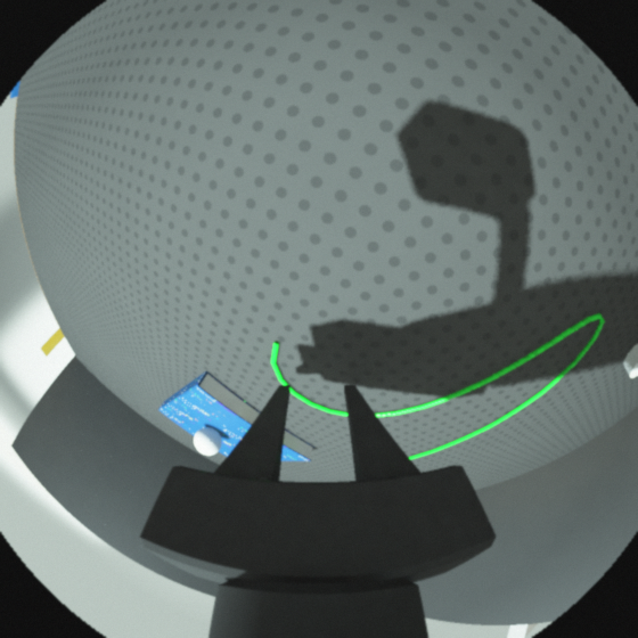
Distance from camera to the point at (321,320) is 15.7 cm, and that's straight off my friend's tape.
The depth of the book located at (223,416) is 26.4 cm.
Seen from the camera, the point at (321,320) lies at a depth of 15.7 cm.
